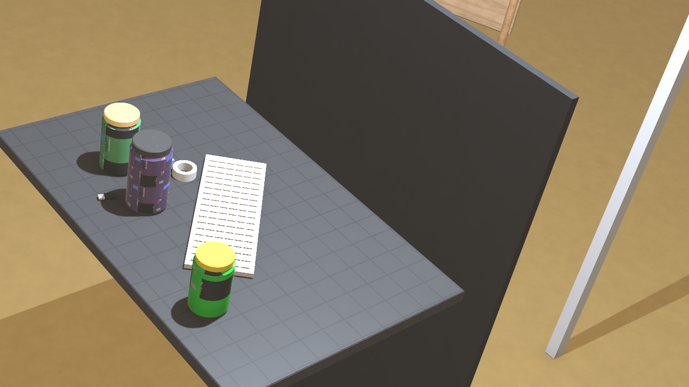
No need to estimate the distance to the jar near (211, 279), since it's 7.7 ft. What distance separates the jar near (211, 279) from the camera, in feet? 7.7 ft
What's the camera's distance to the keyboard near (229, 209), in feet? 9 ft
